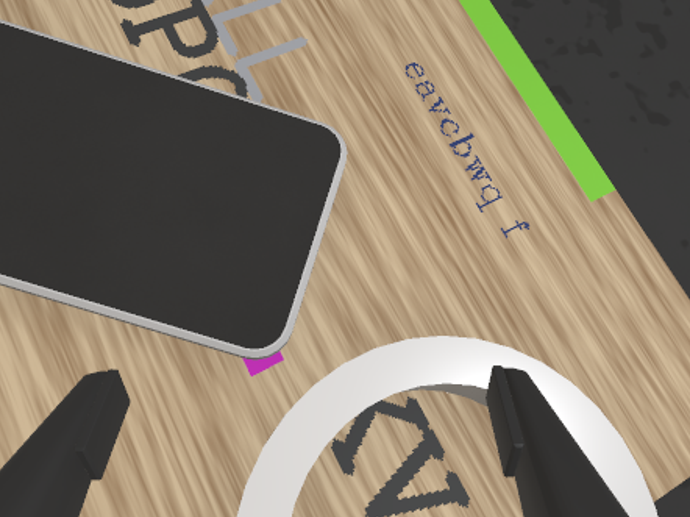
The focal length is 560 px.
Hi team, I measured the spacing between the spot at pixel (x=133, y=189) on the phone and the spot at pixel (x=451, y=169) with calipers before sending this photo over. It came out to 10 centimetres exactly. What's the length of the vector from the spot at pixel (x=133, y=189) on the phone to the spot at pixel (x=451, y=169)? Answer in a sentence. I get 10 centimetres.
